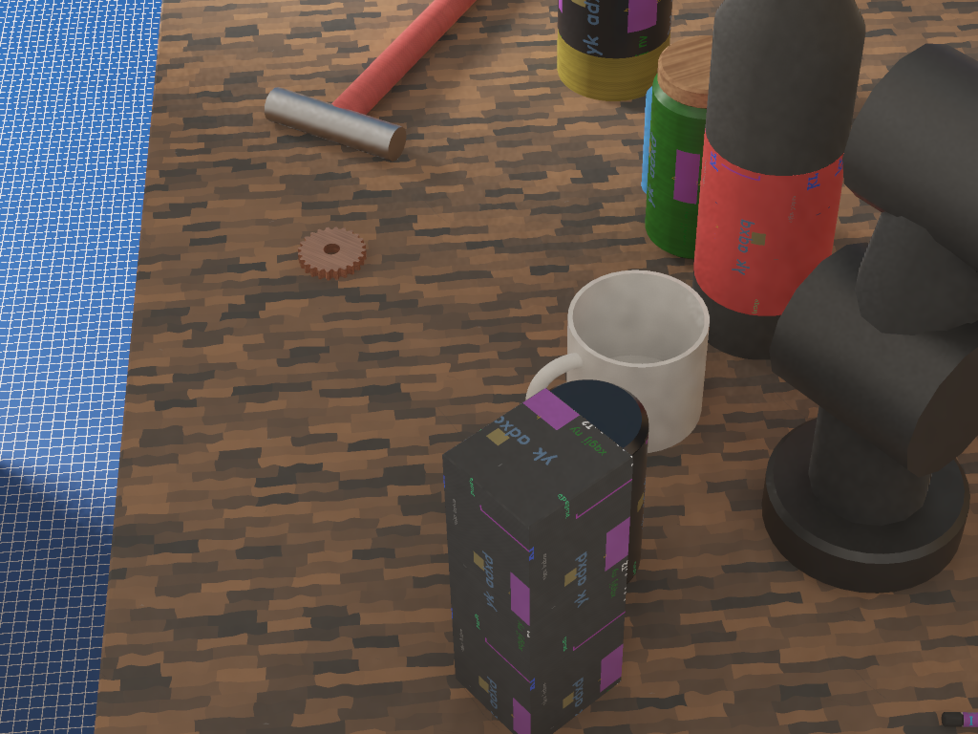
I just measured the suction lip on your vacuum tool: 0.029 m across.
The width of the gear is 0.048 m.
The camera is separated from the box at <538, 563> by 0.843 m.
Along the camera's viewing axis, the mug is 1.147 m out.
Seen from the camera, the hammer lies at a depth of 1.342 m.
